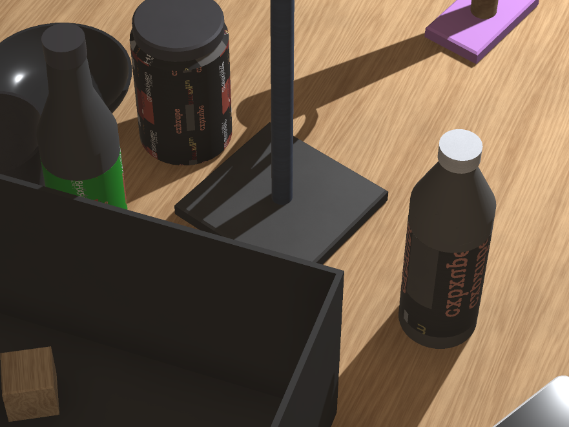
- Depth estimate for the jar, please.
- 1160 millimeters
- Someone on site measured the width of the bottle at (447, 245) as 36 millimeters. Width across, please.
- 36 millimeters
